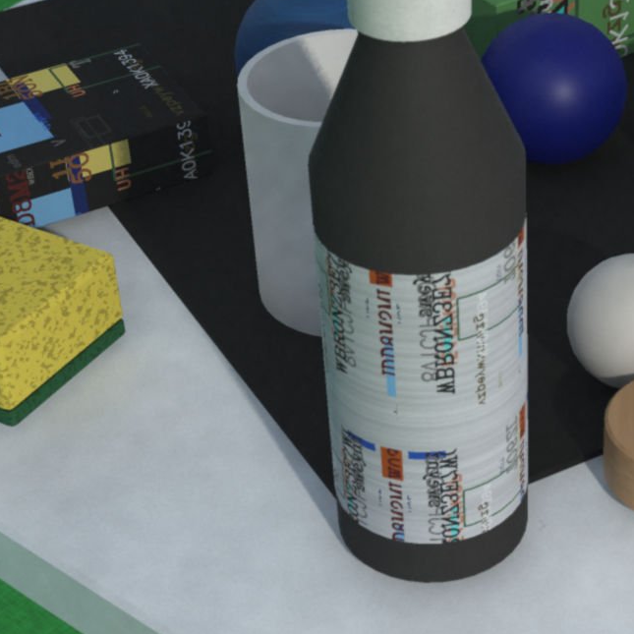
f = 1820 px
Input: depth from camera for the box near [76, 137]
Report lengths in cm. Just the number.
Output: 68
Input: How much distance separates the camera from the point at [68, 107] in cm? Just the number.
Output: 69.8
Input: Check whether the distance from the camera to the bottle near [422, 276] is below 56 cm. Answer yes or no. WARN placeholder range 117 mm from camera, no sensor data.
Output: yes
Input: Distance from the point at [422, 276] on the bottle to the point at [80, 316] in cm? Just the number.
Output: 18.1
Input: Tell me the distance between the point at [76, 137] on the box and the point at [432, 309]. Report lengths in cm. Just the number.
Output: 25.9
